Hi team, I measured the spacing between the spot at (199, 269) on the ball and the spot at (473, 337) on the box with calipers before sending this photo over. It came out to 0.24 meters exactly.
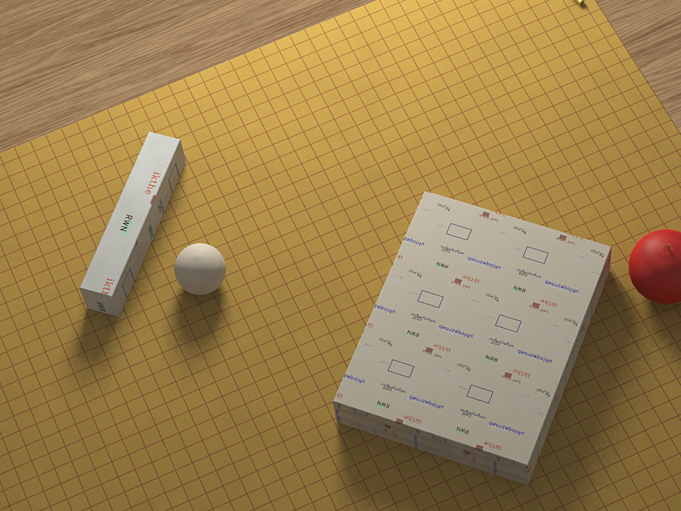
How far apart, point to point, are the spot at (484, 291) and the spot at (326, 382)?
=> 0.15 meters.
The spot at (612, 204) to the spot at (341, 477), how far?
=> 0.34 meters.
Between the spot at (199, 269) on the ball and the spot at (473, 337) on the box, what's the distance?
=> 0.24 meters.
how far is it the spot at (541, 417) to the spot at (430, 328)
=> 0.12 meters.
